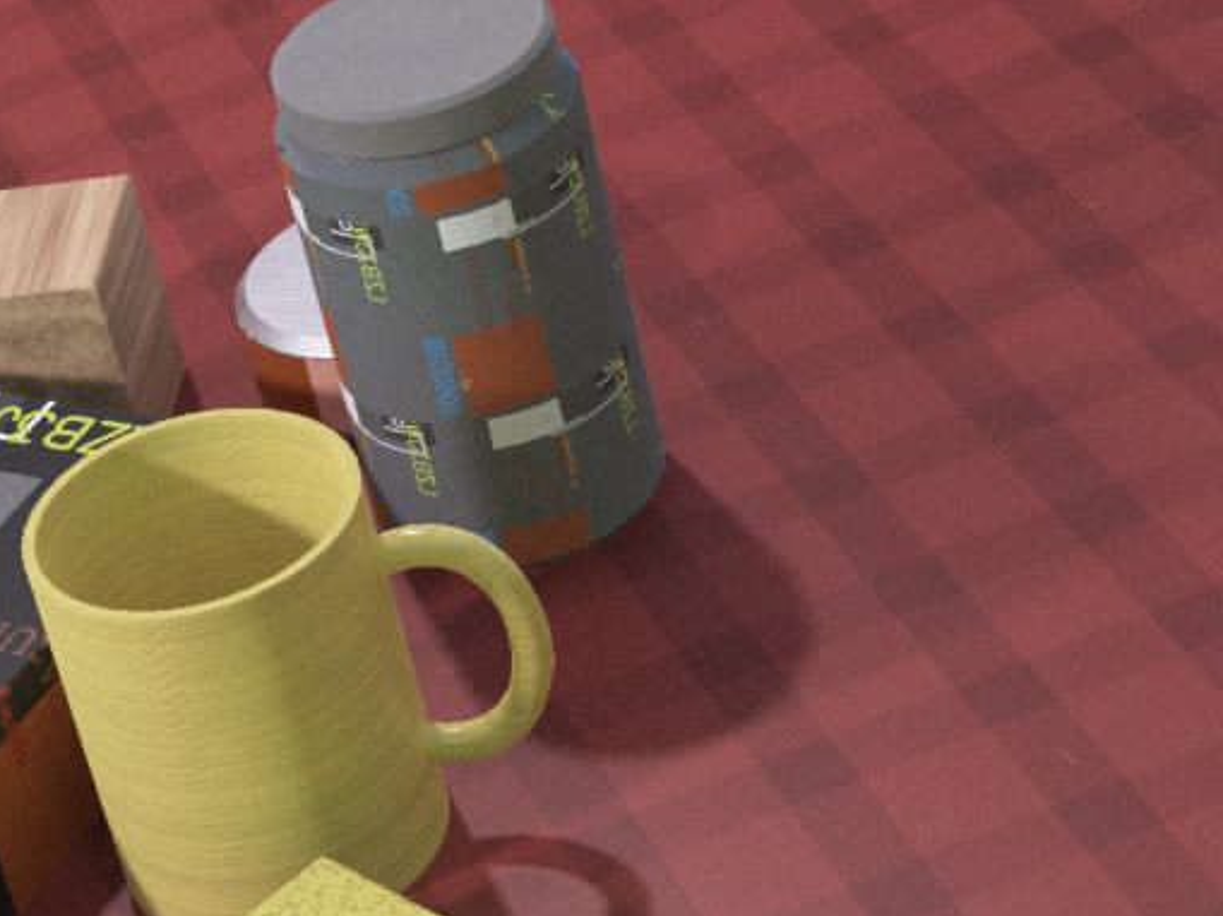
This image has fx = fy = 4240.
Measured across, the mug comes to 11cm.
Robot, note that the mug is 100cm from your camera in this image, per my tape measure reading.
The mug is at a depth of 100cm.
